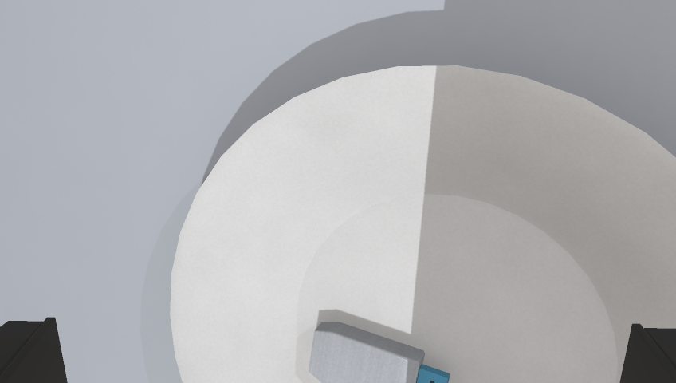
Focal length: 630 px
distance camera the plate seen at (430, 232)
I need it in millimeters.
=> It's roughly 185 mm from the lens.
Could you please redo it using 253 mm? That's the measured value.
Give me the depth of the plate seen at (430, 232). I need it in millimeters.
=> That's given as 253 mm.
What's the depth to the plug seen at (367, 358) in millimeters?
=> Depth: 267 mm.
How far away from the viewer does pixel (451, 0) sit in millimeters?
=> 232 mm from the camera.
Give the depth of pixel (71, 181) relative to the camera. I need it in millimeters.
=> 324 mm.
